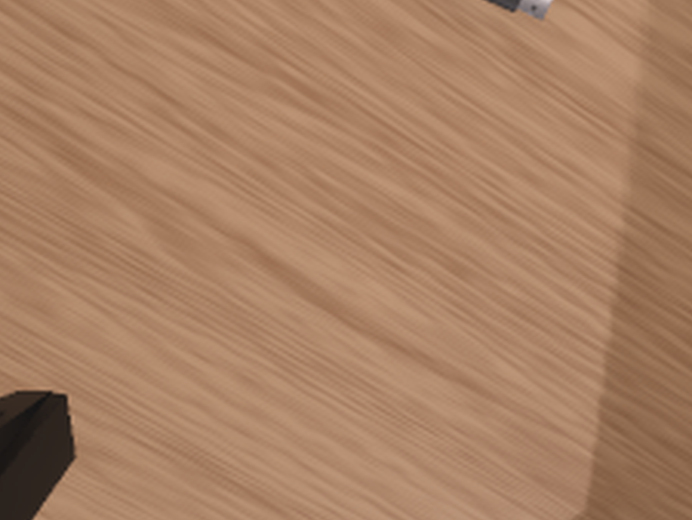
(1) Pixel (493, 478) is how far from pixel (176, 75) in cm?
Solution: 25.1 cm
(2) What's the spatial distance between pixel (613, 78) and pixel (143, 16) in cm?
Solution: 20 cm
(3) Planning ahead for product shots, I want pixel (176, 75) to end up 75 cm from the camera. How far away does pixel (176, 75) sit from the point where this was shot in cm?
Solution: 43.6 cm
